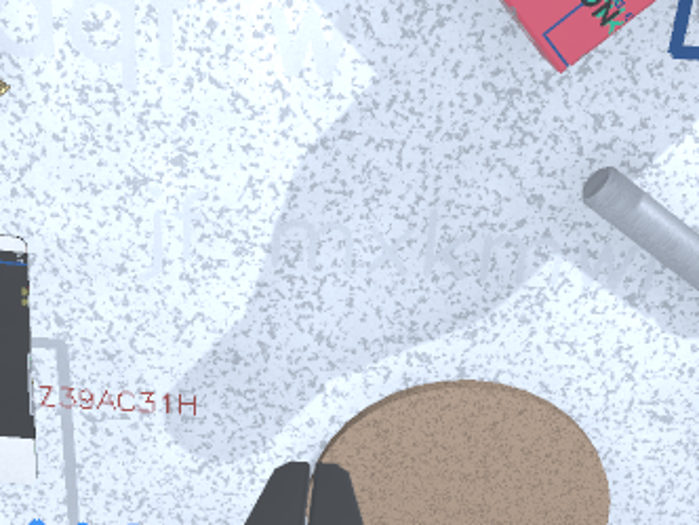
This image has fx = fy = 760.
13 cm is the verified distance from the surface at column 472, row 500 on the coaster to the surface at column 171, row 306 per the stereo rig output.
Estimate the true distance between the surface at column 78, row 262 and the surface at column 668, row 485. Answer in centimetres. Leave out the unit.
22.6

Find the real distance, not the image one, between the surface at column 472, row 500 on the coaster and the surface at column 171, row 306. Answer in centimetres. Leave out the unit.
13

